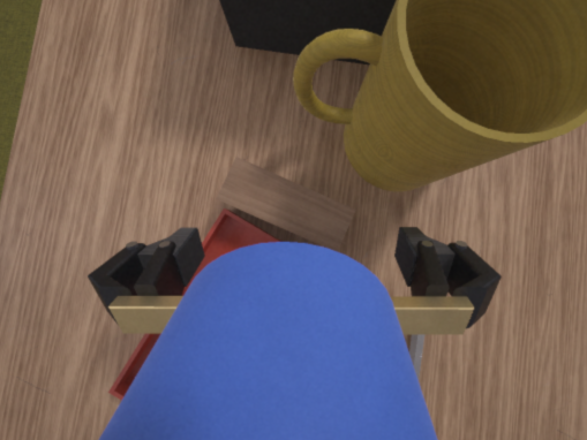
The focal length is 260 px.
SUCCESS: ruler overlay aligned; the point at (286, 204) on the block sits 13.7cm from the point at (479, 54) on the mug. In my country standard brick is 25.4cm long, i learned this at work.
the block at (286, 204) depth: 16cm
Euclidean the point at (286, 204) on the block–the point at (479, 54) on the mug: 13.7cm
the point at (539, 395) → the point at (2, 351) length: 37.8cm
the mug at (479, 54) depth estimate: 13.3cm
